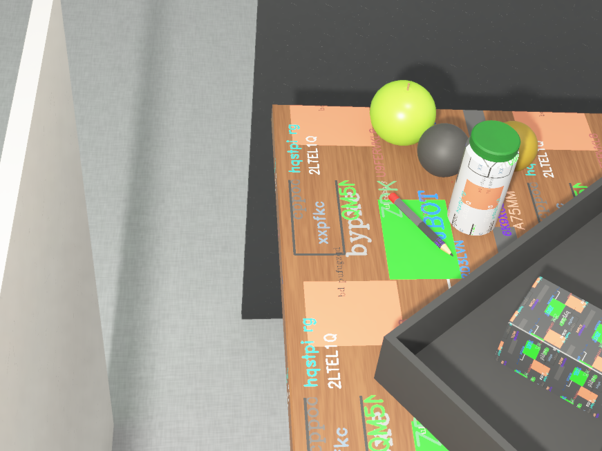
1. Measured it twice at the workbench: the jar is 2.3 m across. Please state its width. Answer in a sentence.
I think there's been a mix-up: it looks like 2.3 inches, not 2.3 m.
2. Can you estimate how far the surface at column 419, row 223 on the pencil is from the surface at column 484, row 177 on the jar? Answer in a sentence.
They're about 4.3 inches apart.
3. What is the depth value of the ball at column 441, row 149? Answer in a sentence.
It's about 46 inches away.
